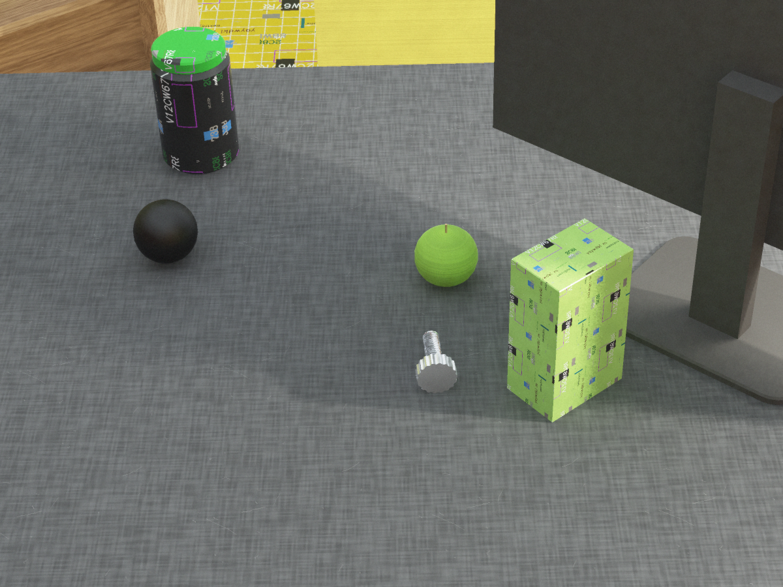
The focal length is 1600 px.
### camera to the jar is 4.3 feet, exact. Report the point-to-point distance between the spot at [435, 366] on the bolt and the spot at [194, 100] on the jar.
1.1 feet.

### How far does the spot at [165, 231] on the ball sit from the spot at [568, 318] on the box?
1.1 feet.

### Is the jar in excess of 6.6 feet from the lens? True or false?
False.

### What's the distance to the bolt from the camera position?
3.7 feet.

